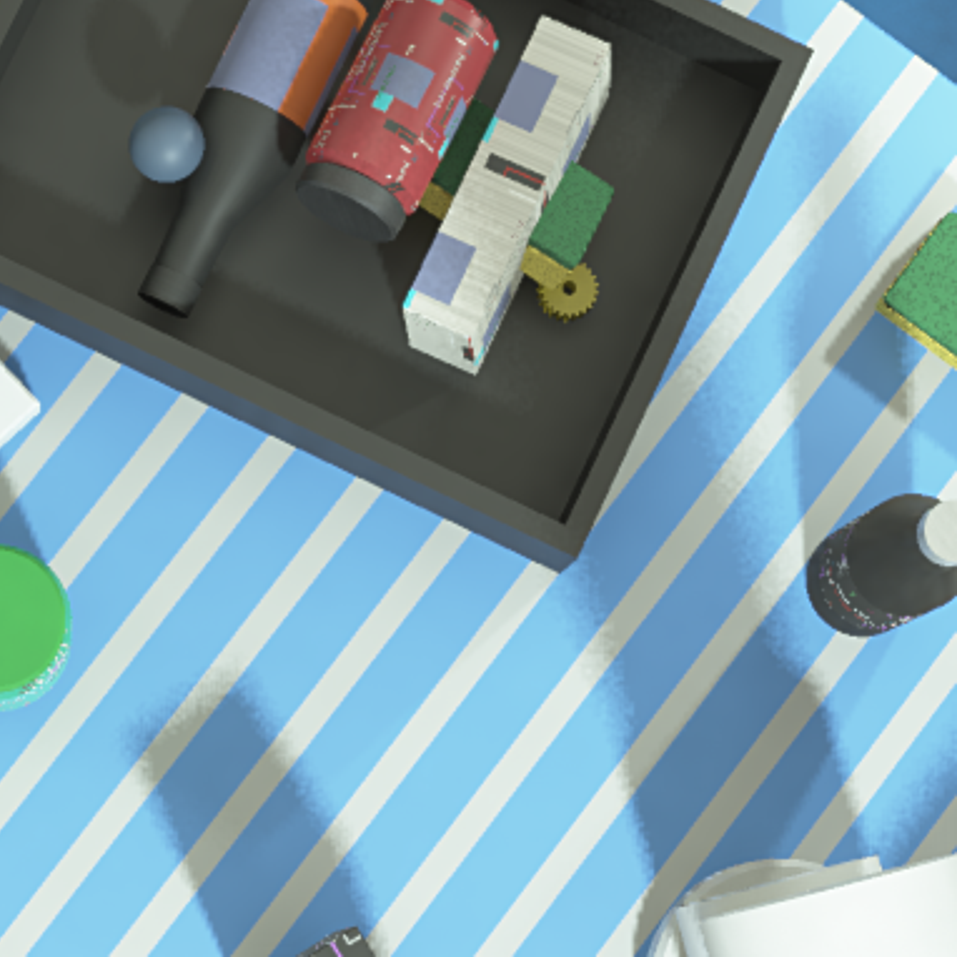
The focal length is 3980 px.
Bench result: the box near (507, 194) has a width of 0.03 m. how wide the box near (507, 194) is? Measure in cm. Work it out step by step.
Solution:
Physical size = 3.0 cm (given)
Answer: 3.0 cm
